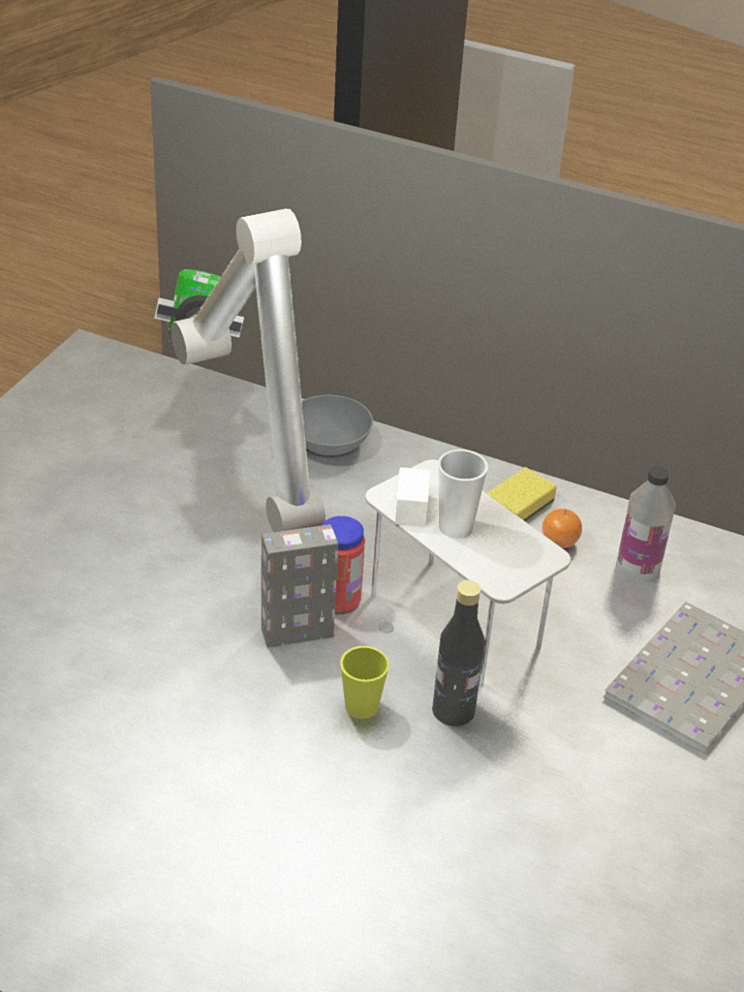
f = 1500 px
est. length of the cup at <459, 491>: 0.12 m
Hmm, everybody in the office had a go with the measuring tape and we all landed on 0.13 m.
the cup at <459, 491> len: 0.13 m
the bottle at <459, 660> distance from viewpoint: 2.12 m
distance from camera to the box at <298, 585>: 2.25 m
